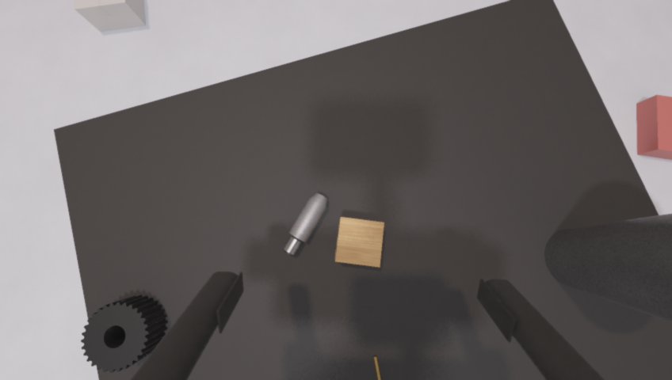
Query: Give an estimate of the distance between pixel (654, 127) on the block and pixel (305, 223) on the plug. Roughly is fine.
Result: approx. 29 centimeters
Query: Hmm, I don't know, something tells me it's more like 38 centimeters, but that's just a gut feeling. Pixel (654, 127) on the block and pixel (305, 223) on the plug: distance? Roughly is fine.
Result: approx. 29 centimeters
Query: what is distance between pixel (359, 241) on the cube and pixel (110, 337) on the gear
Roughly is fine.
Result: approx. 18 centimeters
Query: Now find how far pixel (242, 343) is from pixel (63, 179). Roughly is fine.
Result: approx. 20 centimeters
